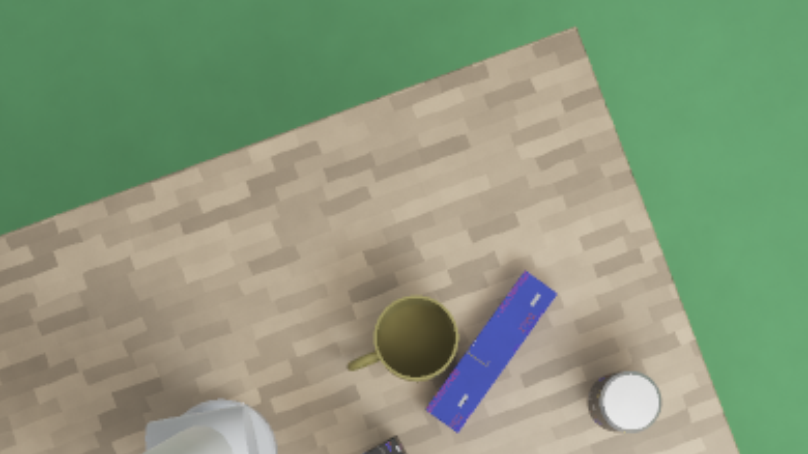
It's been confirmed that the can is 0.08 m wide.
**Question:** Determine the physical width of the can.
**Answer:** 0.08 m.

